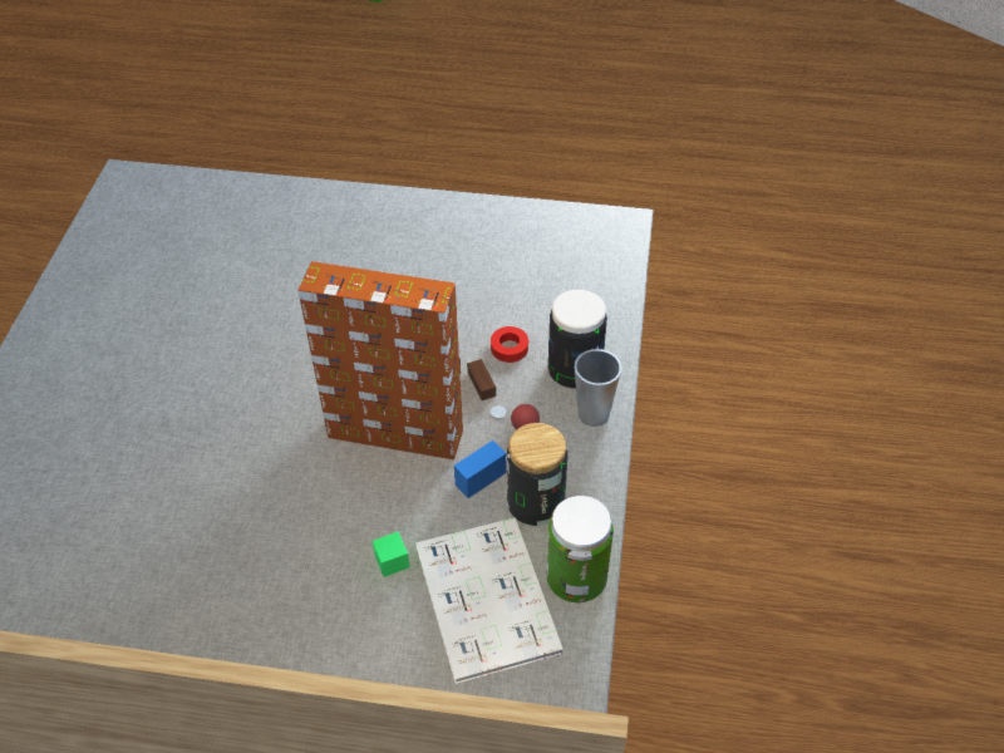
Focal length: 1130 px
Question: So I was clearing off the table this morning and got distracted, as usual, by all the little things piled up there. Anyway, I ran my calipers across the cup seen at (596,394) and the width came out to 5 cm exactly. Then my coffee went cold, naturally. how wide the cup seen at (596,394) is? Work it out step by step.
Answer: Physical span = 5.0 cm (from the question)
So the width is 5.0 cm.
